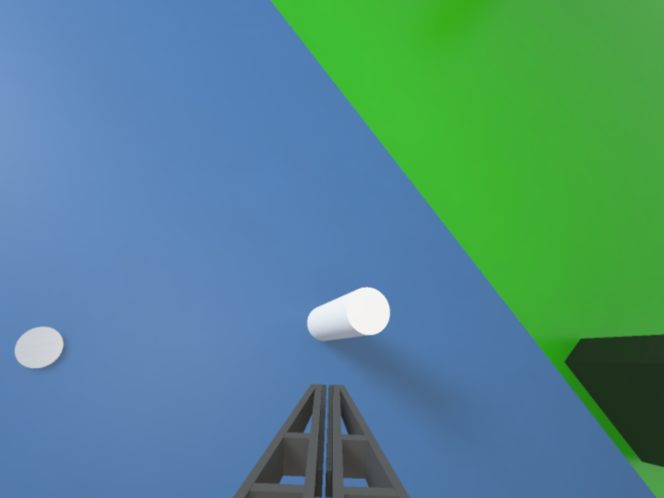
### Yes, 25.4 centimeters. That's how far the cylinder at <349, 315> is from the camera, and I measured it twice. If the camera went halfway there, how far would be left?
12.7 centimeters

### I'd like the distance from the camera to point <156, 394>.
29.8 centimeters

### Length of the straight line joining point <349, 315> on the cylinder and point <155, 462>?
19.2 centimeters

